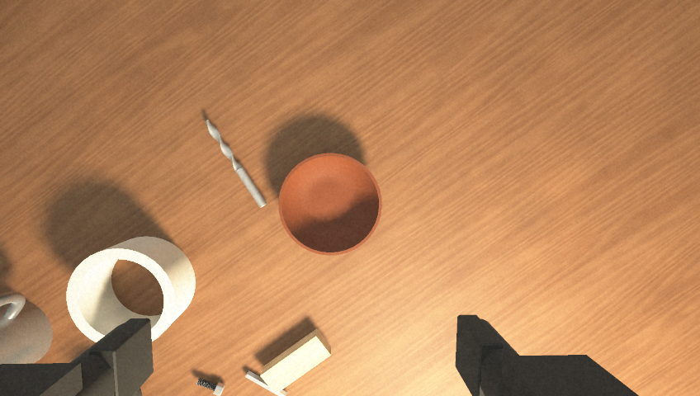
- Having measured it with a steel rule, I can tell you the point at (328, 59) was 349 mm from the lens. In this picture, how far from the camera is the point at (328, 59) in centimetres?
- That's 34.9 centimetres.
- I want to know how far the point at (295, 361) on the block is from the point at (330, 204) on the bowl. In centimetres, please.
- I get 16.9 centimetres.
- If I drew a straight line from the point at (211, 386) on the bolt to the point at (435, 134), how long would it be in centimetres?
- Straight line: 35.7 centimetres.
